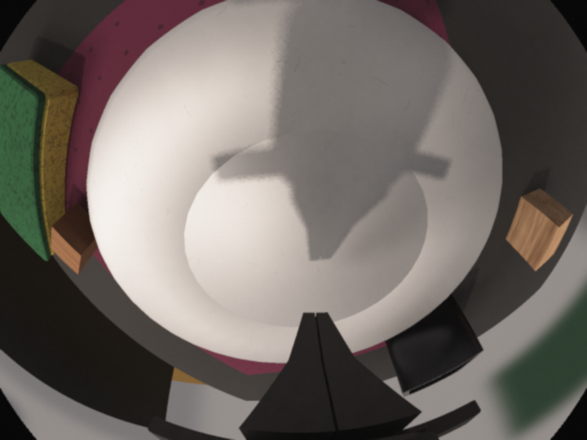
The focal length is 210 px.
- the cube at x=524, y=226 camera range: 11 cm
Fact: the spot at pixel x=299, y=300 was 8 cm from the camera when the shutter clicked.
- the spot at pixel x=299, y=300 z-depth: 8 cm
